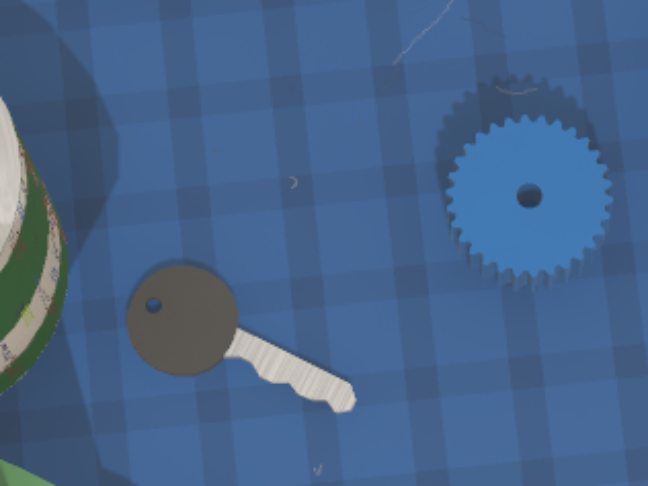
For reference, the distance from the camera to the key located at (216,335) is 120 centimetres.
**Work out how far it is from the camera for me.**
120 centimetres.

